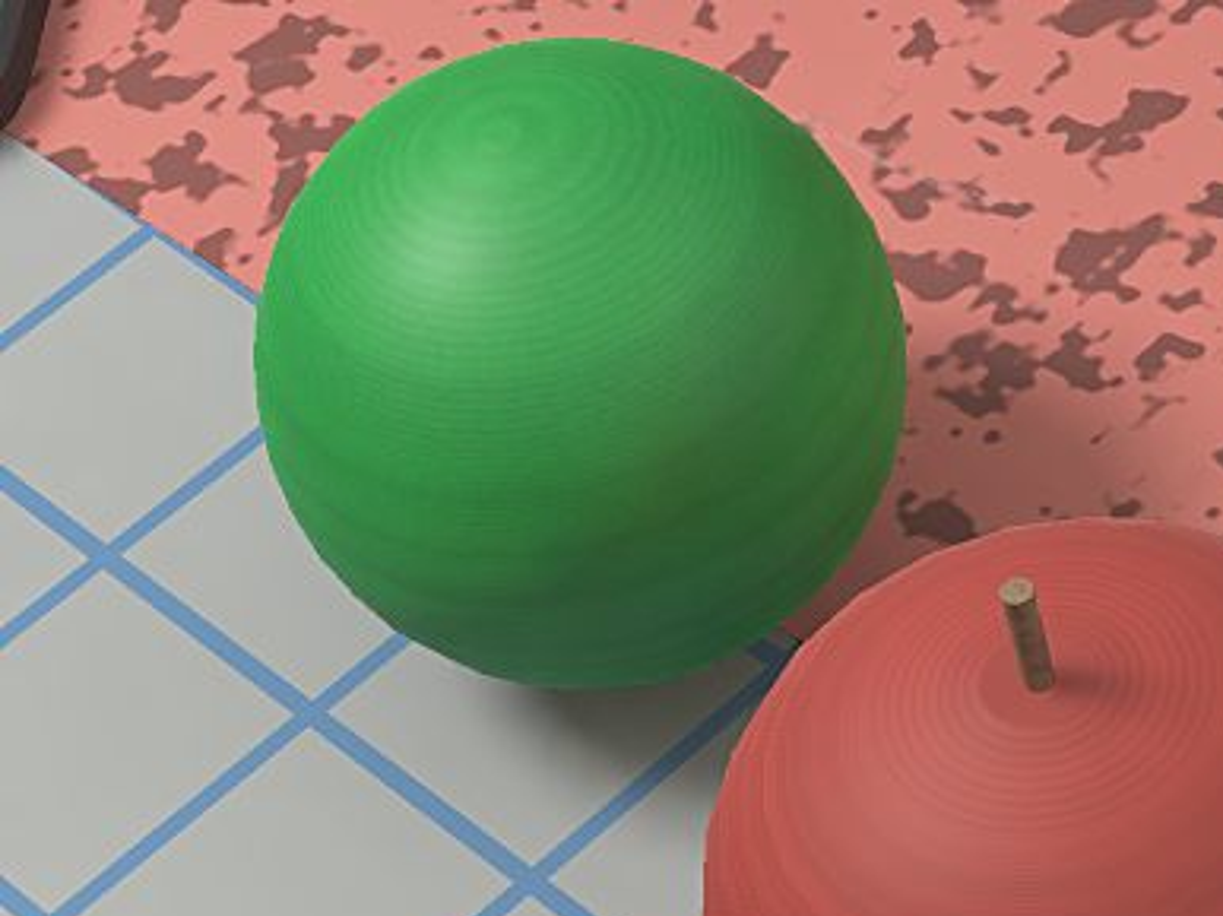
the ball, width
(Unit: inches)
2.2
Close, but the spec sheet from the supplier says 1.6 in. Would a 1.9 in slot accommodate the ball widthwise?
yep
